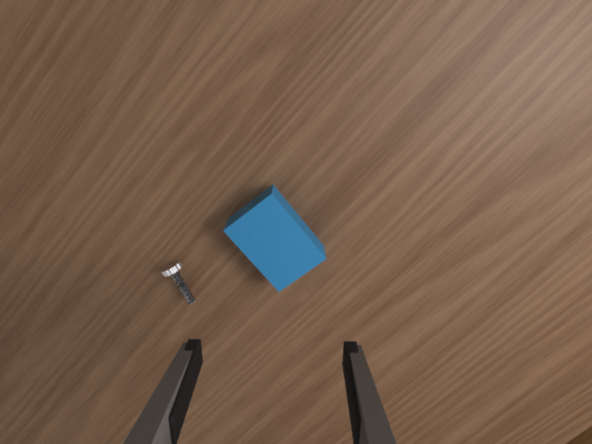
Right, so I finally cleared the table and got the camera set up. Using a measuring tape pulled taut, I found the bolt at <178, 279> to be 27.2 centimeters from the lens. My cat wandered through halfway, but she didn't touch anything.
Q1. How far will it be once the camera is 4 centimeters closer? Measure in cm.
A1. 23.2

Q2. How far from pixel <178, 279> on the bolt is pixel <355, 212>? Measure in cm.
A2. 12.3

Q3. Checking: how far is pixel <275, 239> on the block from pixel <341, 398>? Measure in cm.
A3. 15

